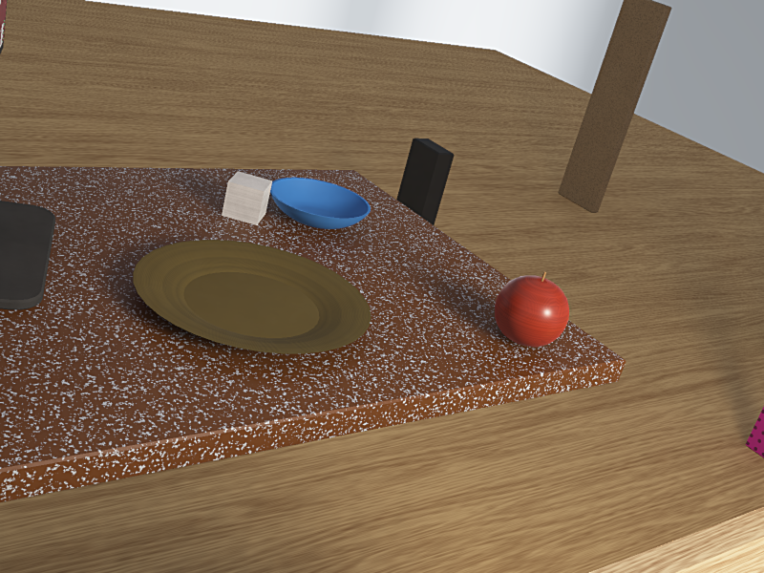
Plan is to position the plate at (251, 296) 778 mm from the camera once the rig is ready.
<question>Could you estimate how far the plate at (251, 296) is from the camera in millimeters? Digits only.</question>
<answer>969</answer>
